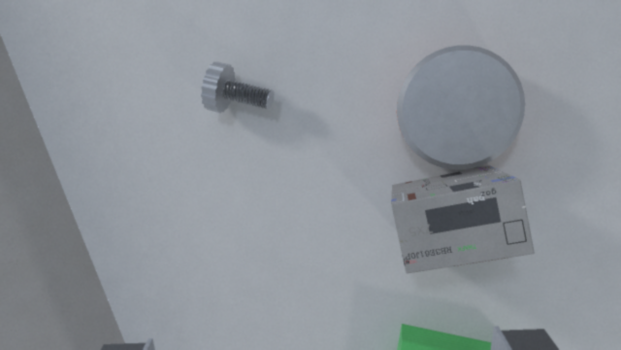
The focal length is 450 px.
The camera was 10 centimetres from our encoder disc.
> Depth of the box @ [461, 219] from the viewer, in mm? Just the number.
263
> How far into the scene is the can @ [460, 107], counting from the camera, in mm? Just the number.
305
